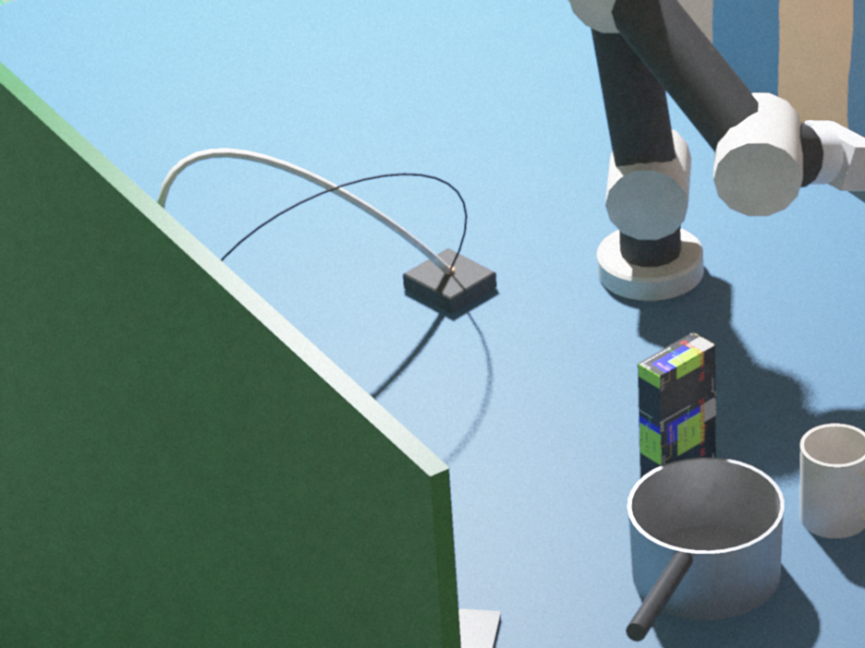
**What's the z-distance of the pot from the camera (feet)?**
roughly 11.4 feet

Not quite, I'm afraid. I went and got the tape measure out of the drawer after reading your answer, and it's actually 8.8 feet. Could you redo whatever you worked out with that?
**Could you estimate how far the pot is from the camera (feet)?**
8.8 feet

